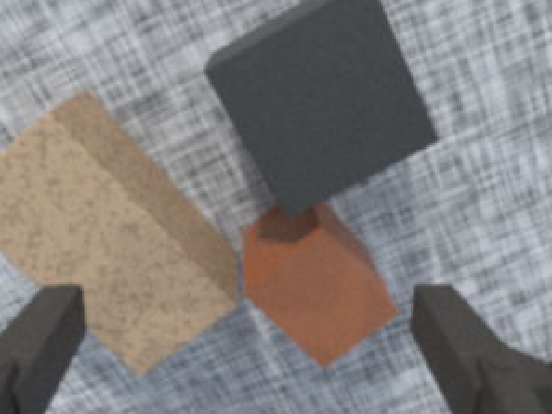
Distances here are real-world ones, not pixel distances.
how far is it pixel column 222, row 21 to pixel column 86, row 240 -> 9.7 cm
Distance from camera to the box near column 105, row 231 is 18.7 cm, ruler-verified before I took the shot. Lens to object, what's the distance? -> 18.7 cm
